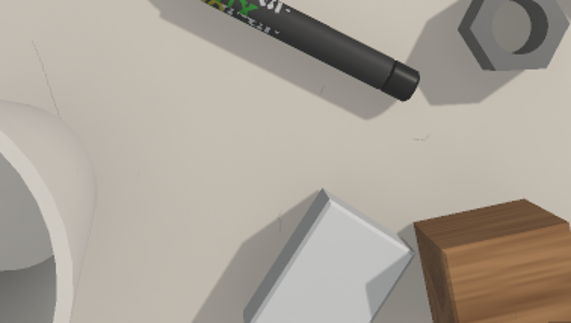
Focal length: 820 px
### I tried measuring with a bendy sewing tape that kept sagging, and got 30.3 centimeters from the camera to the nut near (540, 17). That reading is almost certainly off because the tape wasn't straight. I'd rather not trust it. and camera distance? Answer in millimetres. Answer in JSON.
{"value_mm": 242}

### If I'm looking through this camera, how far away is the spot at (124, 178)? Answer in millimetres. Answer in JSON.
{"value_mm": 249}

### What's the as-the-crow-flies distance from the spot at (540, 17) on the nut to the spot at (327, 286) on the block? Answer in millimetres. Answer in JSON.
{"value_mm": 101}

